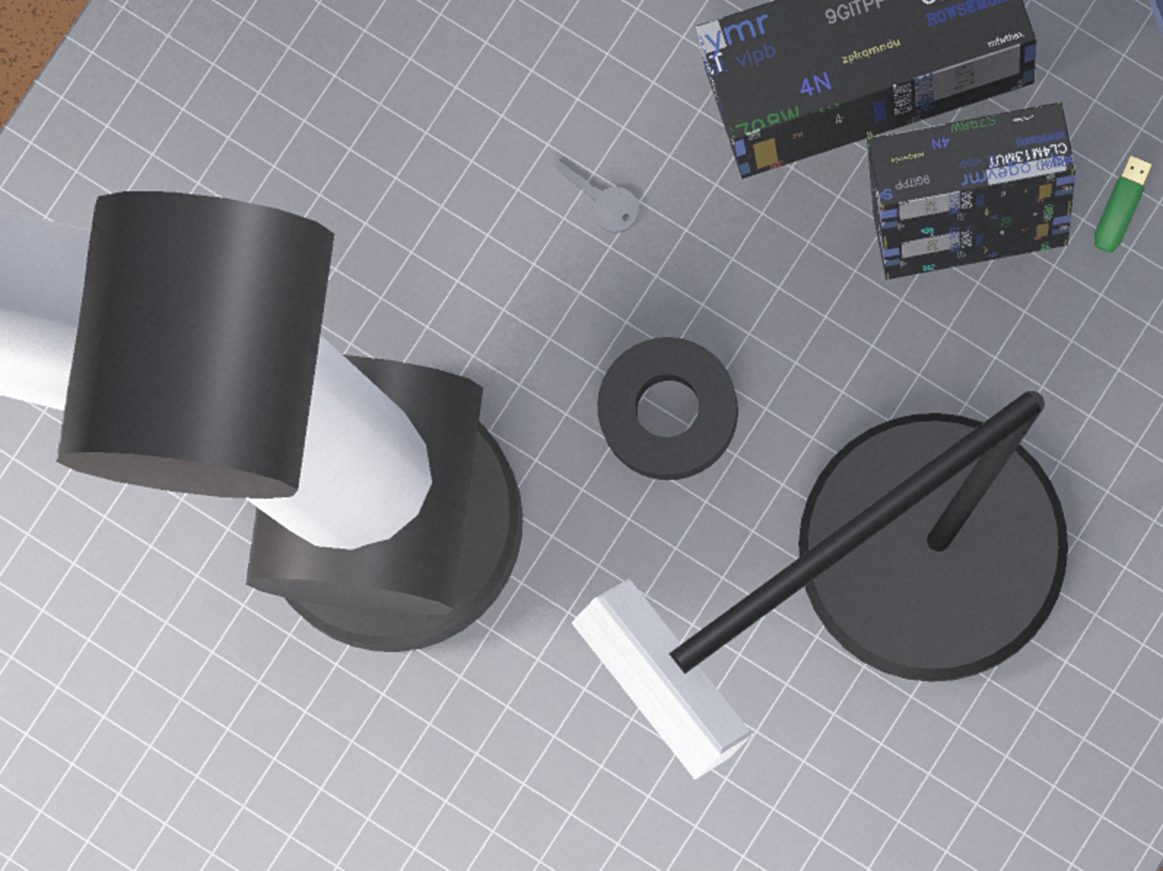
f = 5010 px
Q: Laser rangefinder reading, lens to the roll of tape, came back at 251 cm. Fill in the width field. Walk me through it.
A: Distance = 251.0 cm (as stated)
Endpoints: (597, 408), (737, 408)
Span in the image = 737 - 597 = 140 px
Physical span = distance × span in the image / focal length = 251.0 × 140 / 5010 = 7.0 cm
